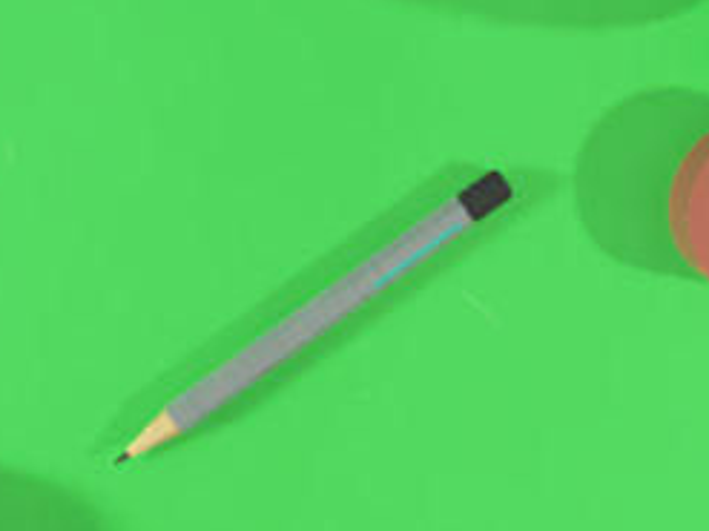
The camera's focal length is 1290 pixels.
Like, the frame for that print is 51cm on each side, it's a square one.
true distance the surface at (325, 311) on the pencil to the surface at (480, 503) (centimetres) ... 7.4
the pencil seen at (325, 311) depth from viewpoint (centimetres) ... 34.6
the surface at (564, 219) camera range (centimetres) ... 35.3
